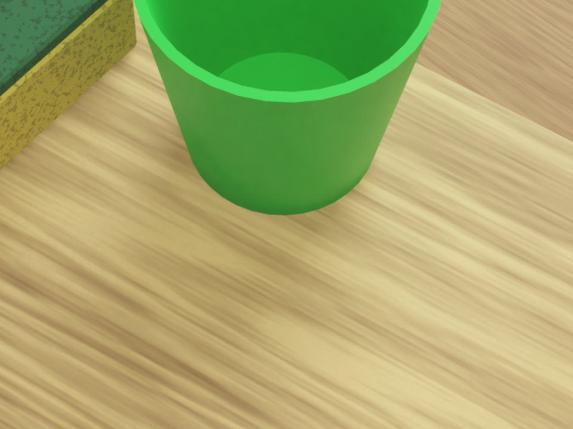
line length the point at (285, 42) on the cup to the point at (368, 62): 0.03m
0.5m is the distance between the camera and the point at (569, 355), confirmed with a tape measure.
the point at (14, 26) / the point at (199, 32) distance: 0.05m
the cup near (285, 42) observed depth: 0.54m
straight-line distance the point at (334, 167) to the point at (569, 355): 0.08m
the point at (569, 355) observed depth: 0.5m
